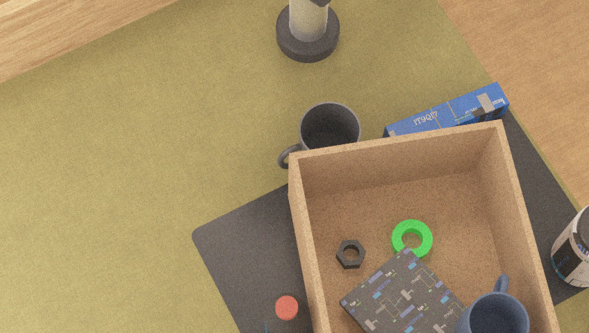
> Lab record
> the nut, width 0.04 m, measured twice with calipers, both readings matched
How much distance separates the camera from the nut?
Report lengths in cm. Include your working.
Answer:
Actual span ~ 4.0 cm (as stated)
Edges: (338, 248), (363, 259)
Span in the image = sqrt((363 - 338)**2 + (259 - 248)**2) = 27 px
Focal length ~ 1020 px
Distance from the camera = focal length * actual span / span in the image = 1020 * 4.0 / 27 = 151.1 cm
